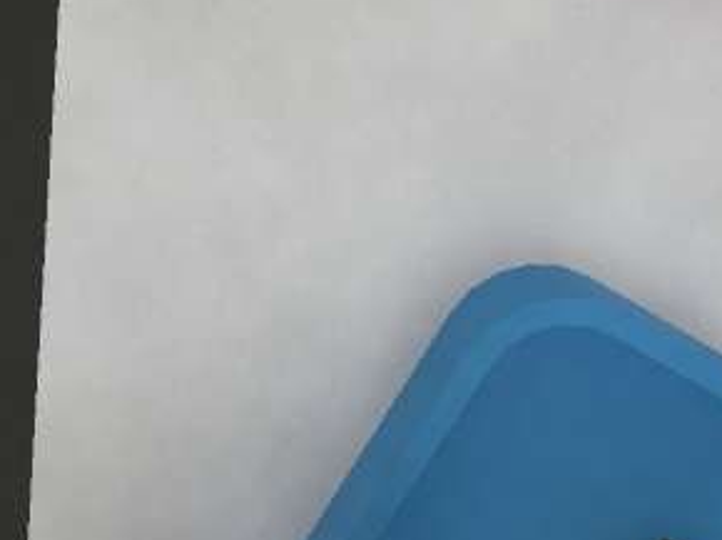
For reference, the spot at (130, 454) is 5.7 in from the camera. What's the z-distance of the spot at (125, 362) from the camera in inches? 5.6 in
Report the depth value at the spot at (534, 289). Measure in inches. 5 in
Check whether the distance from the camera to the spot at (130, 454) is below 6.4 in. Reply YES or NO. YES
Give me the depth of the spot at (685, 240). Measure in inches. 5.5 in
